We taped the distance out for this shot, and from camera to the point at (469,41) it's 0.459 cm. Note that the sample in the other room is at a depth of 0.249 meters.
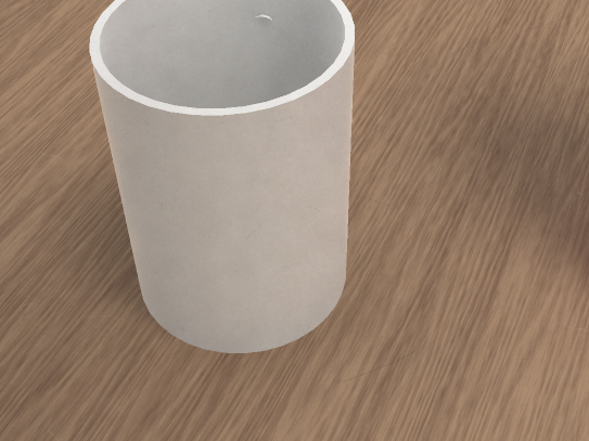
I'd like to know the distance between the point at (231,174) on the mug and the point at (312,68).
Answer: Roughly 0.071 meters.
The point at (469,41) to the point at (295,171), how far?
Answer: Roughly 0.224 meters.
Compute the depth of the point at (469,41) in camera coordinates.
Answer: It looks closer to 0.459 meters, so I'd double-check that 0.459 cm.
